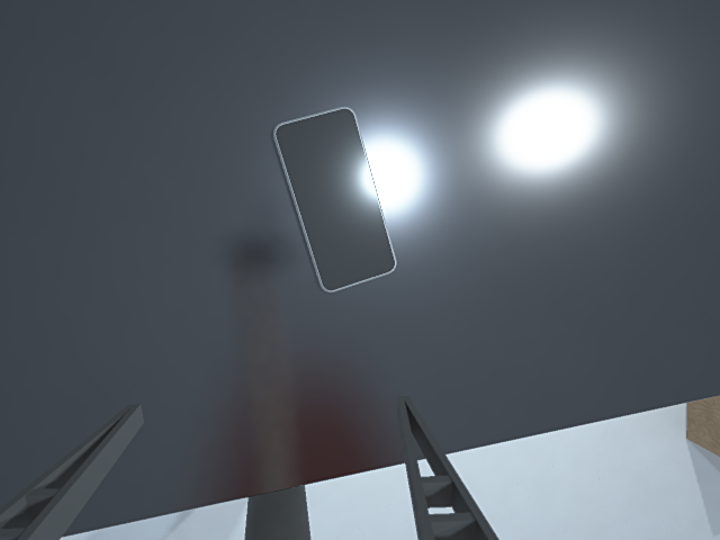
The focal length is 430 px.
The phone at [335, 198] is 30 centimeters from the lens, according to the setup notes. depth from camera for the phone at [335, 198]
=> The camera depth at the phone at [335, 198] is 30 centimeters.
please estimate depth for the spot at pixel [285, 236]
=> The spot at pixel [285, 236] has a depth from the camera of 30.3 centimeters.
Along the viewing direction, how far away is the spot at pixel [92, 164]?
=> The spot at pixel [92, 164] sits 27.4 centimeters from the camera.
